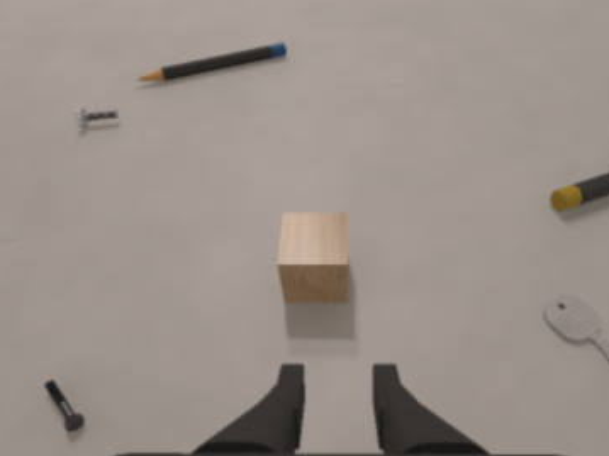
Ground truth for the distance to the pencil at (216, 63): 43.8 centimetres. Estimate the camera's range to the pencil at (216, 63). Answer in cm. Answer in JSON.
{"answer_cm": 43.8}
